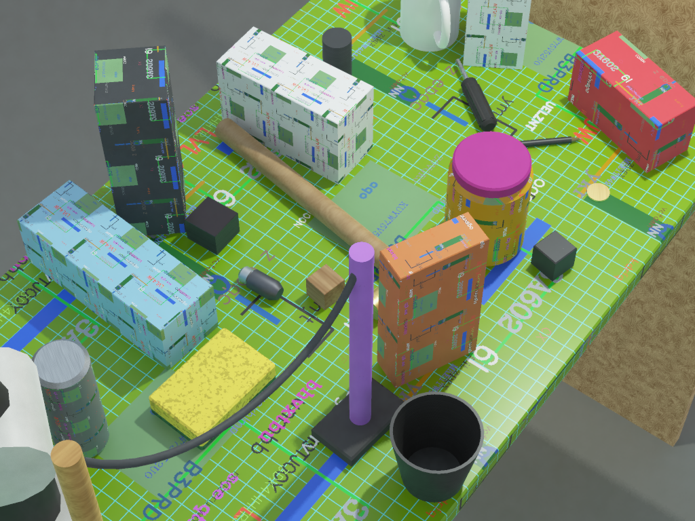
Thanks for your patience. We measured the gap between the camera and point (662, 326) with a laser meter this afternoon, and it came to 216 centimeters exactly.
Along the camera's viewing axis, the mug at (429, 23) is 166 centimeters out.
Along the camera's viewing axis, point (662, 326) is 216 centimeters out.
